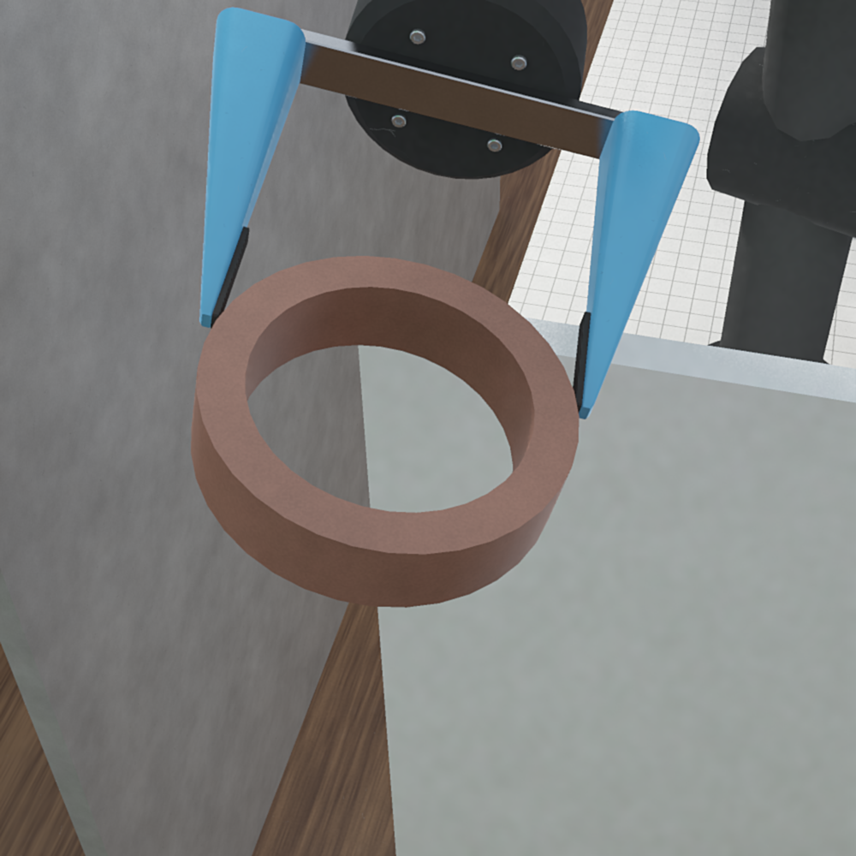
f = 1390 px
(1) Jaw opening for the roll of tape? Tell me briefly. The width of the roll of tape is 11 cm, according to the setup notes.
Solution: 11 cm wide.
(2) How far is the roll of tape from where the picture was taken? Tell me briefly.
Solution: 37.7 cm.
